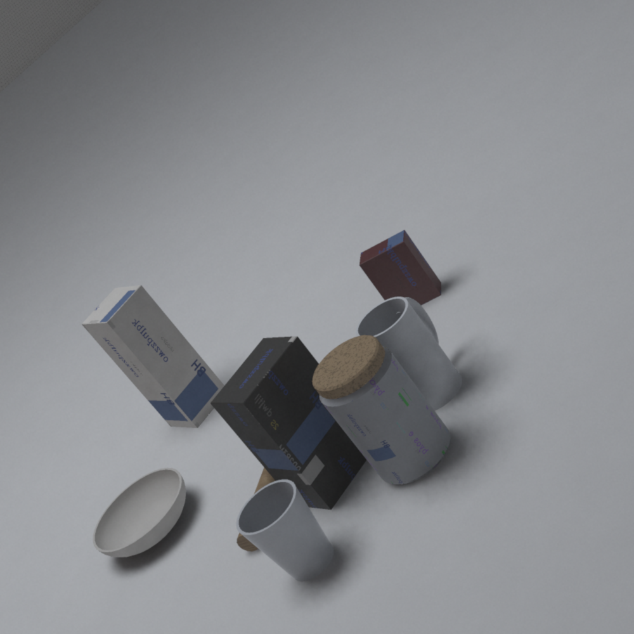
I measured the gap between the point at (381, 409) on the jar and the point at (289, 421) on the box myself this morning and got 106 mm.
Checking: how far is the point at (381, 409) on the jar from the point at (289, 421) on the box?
106 mm
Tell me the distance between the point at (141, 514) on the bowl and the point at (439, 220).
About 525 mm
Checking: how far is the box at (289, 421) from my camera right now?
About 1205 mm
